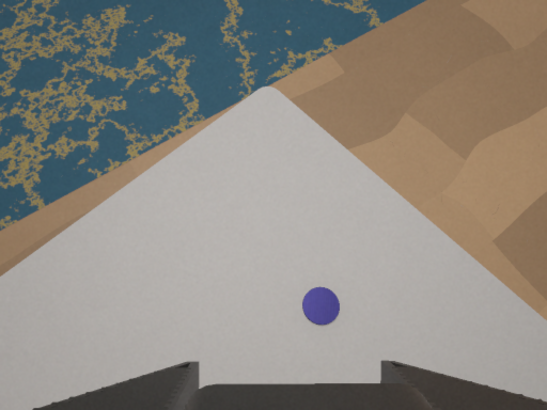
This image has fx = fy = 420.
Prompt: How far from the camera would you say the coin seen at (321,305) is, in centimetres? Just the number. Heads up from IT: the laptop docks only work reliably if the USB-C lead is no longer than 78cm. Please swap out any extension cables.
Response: 26.7

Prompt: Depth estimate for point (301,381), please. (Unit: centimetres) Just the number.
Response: 25

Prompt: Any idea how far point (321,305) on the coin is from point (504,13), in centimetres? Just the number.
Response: 32.5

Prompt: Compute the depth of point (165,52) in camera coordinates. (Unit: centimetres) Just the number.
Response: 129.3

